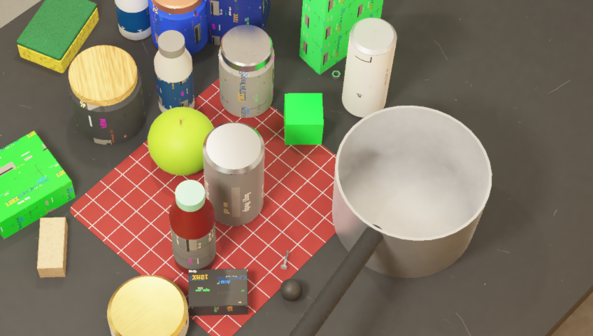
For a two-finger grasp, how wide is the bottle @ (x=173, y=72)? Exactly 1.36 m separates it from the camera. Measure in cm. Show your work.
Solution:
Distance ≈ 136.0 cm (as stated)
Edge pixels: (155, 72), (191, 68)
Apparent size = √((191 − 155)² + (72 − 68)²) = 36 px
Focal length ≈ 1200 px
Physical size = distance × apparent size / focal length = 136.0 × 36 / 1200 = 4.1 cm
